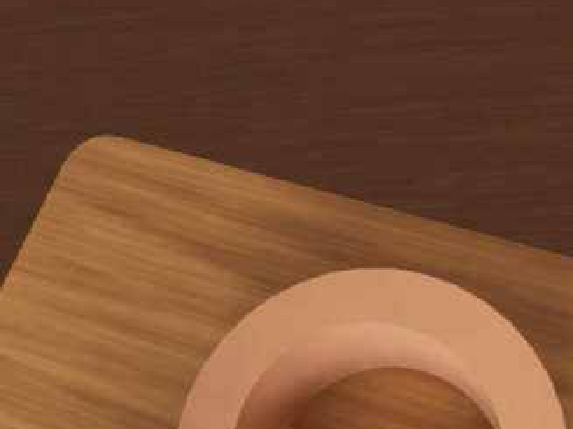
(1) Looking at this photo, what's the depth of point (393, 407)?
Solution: Point (393, 407) sits about 30.1 cm away.
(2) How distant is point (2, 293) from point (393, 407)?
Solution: About 15.7 cm apart.
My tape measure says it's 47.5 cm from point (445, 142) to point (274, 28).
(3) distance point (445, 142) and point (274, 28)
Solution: It comes to 47.5 cm.
